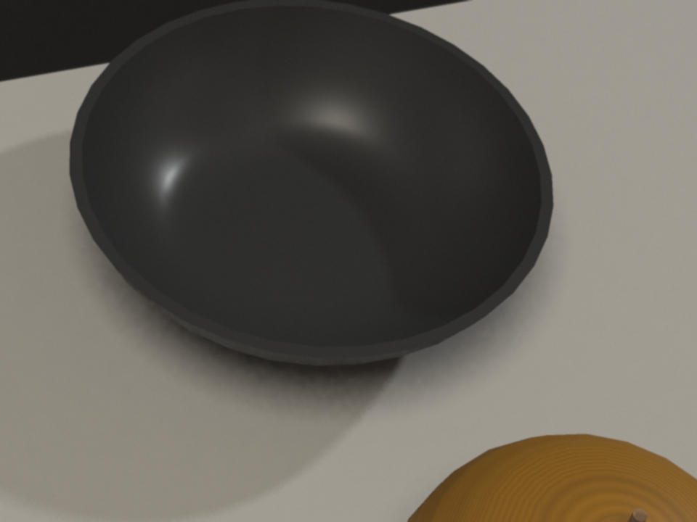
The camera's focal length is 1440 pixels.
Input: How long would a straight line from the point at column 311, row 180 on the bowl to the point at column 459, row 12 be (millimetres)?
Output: Approximately 91 millimetres.
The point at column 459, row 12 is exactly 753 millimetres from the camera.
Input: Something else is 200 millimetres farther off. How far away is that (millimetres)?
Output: Going by the figure you gave, it's 953 millimetres.
